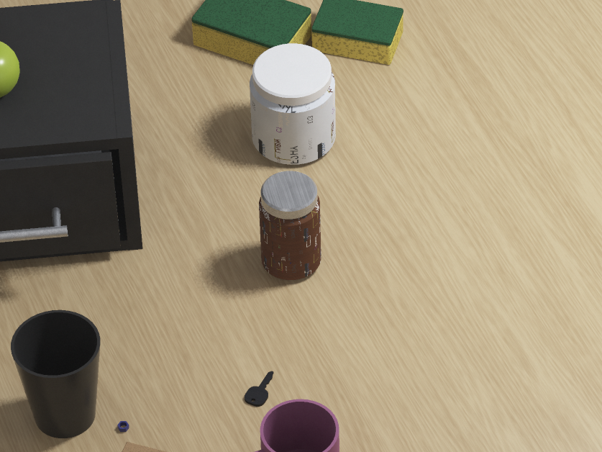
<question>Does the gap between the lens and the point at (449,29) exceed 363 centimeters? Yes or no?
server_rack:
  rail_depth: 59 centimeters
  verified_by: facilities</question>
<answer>no</answer>
